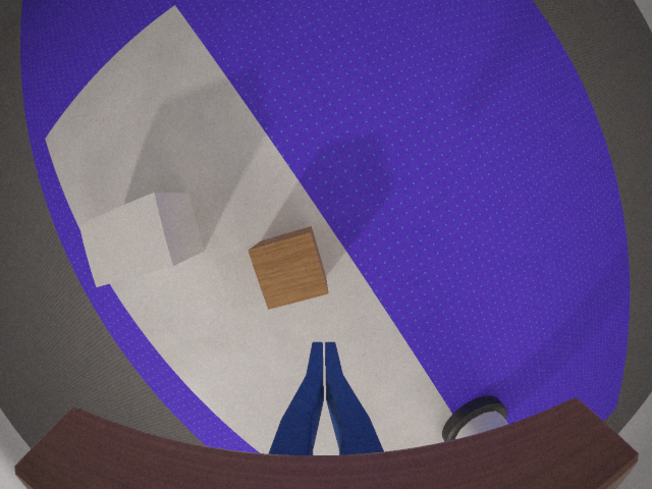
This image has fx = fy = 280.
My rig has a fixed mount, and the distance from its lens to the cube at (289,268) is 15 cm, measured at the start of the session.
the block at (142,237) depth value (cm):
13
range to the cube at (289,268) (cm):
15
